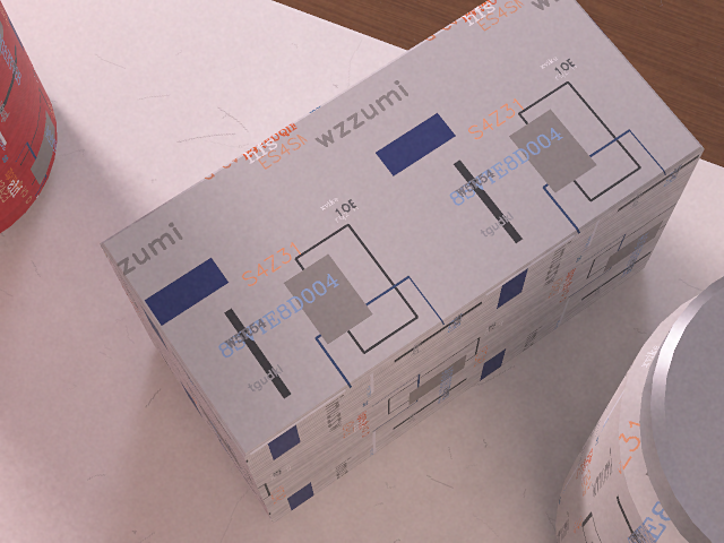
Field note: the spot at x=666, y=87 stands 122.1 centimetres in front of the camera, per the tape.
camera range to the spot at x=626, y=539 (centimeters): 26.6
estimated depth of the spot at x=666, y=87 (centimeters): 122.1
